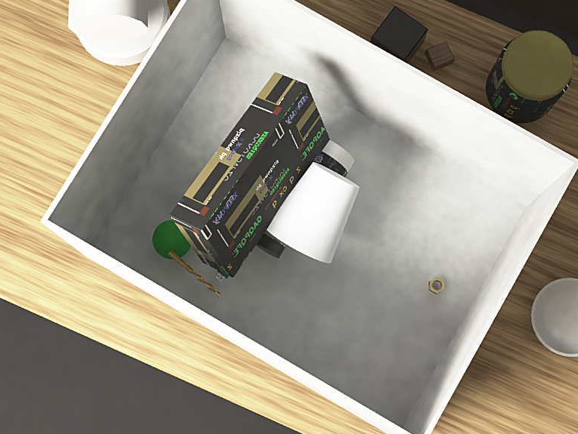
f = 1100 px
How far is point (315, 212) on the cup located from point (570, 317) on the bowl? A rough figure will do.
13 inches
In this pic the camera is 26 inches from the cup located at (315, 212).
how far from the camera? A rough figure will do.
26 inches
